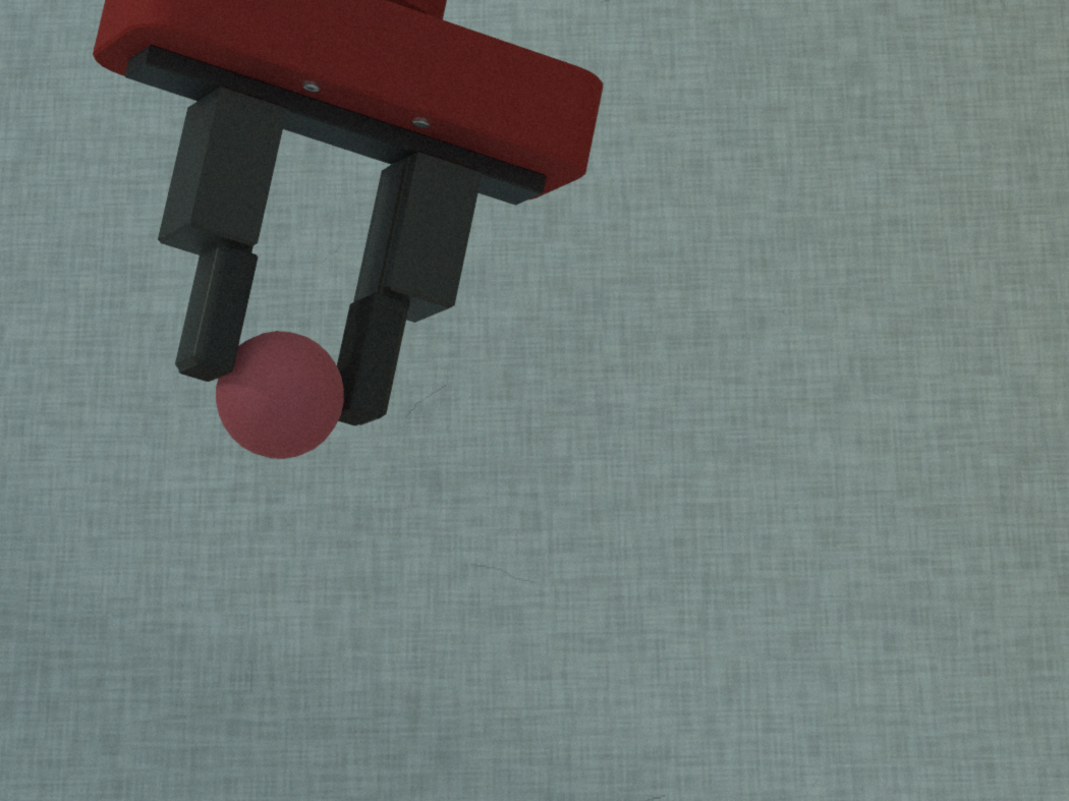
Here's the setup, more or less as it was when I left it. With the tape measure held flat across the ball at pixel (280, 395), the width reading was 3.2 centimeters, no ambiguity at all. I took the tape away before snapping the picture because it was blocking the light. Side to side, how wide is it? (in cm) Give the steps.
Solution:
Physical span = 3.2 cm (given)
So the width is 3.2 cm.
